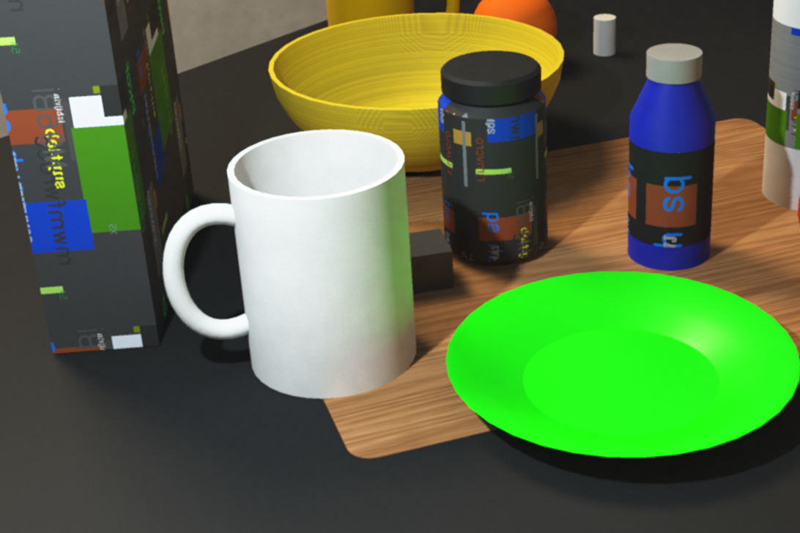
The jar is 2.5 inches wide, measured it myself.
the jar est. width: 2.5 inches
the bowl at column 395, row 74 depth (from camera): 42.1 inches
